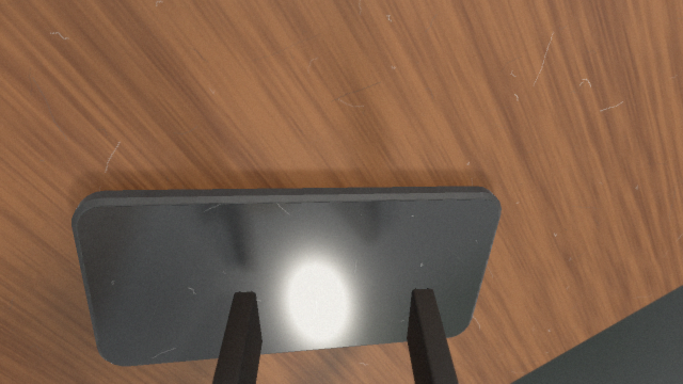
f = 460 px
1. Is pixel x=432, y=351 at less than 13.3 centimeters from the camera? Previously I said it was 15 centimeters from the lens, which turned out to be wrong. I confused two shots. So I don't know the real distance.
Yes.
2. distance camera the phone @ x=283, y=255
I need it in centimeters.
15.5 centimeters.
